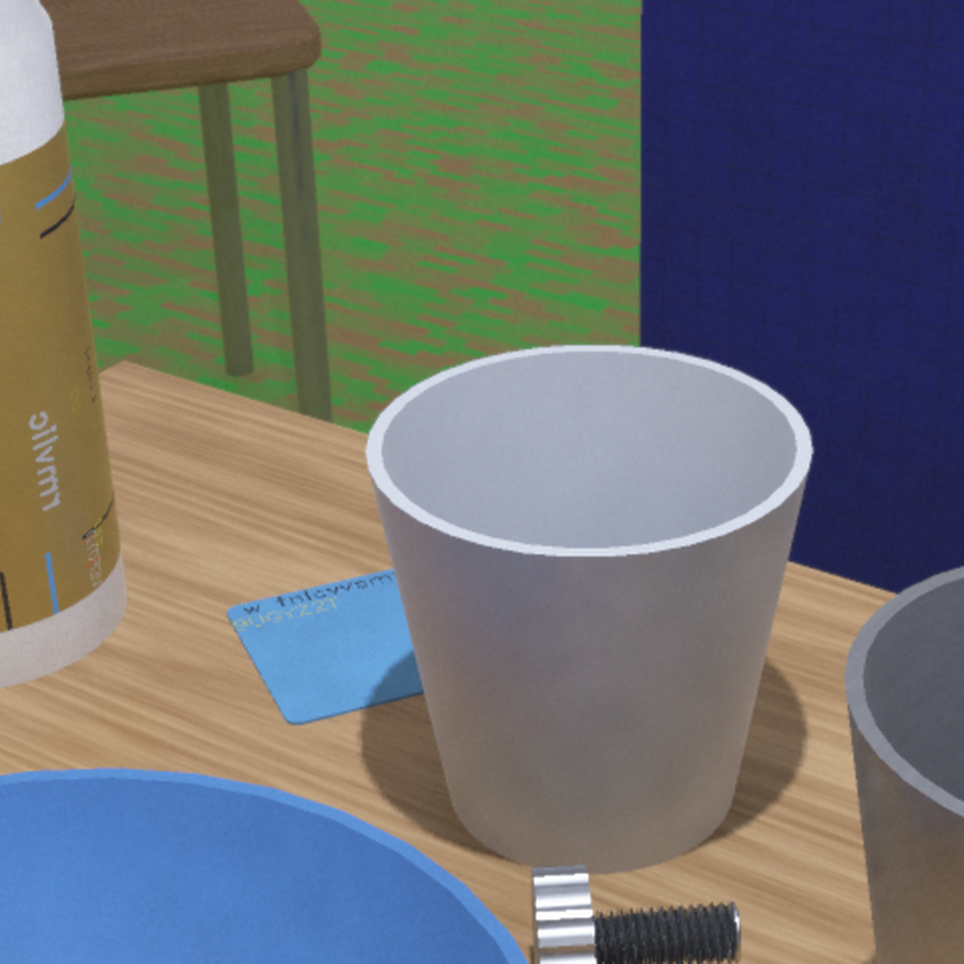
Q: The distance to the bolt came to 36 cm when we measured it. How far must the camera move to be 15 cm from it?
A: 21 cm.
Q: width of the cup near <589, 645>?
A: 6.8 cm.
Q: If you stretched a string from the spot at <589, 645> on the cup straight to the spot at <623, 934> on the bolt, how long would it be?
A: 4.8 cm.
